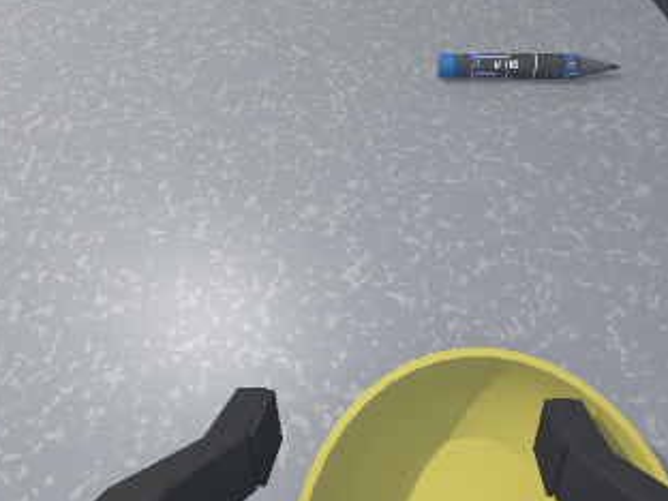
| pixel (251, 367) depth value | 184 millimetres |
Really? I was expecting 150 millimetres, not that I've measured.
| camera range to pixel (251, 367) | 184 millimetres |
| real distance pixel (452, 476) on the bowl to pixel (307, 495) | 57 millimetres |
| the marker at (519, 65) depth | 223 millimetres |
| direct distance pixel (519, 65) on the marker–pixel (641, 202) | 110 millimetres |
